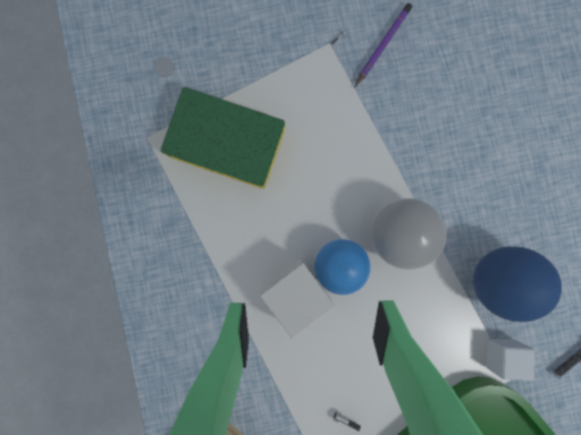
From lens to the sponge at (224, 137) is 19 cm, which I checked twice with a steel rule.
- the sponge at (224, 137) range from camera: 19 cm
